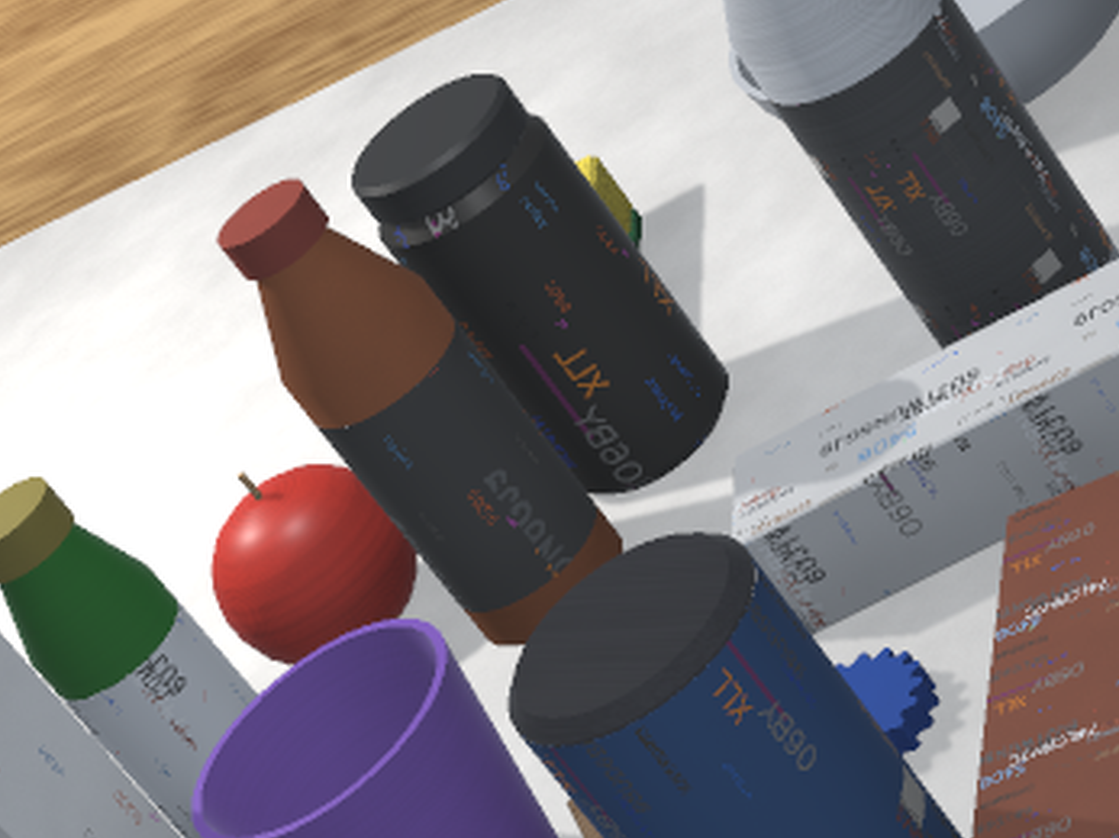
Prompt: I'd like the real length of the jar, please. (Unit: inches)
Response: ~5.4 inches

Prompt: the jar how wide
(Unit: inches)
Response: ~2.2 inches

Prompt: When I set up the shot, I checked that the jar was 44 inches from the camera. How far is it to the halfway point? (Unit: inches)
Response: 22 inches

